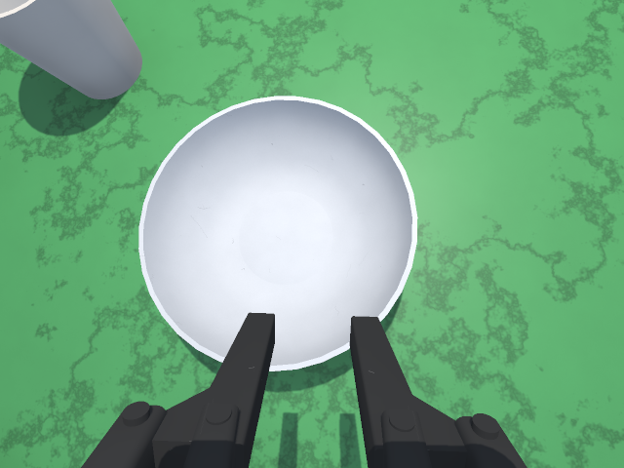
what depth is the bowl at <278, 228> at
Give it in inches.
10.2 inches

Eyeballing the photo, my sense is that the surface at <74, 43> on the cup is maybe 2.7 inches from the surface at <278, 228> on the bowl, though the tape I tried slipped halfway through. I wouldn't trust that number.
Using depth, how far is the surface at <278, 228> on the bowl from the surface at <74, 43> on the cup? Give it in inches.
7.4 inches

